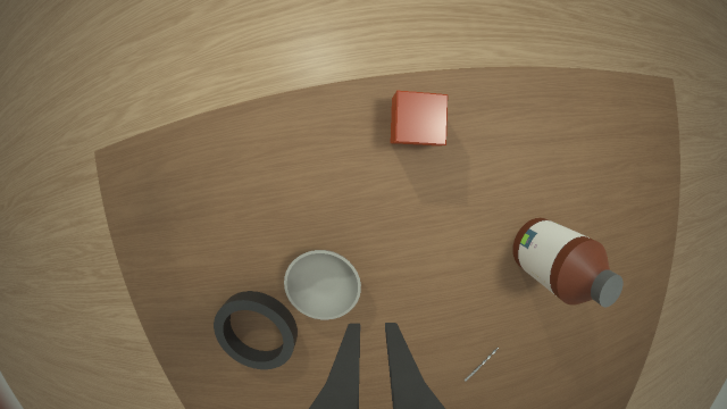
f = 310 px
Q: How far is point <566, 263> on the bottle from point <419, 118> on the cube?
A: That's roughly 18.5 centimeters.
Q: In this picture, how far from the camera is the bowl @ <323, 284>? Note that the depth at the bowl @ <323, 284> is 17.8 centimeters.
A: No need to estimate: it's 17.8 centimeters.
